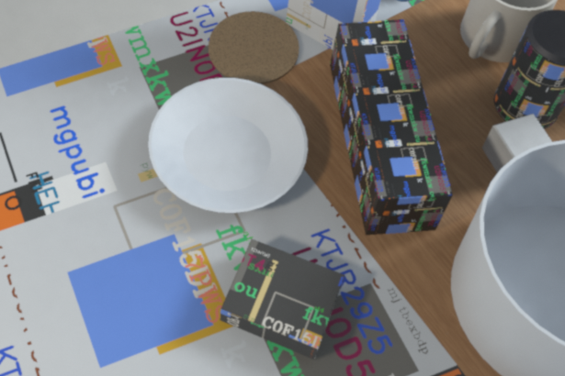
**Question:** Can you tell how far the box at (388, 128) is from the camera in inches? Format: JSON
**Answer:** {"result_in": 33.4}

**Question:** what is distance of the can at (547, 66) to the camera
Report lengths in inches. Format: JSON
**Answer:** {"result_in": 33}

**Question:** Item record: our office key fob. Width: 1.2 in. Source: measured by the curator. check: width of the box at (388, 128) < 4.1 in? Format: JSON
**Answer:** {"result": true}

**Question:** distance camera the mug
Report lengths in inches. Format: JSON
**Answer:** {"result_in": 36.3}

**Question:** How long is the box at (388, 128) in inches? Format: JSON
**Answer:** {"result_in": 8.5}

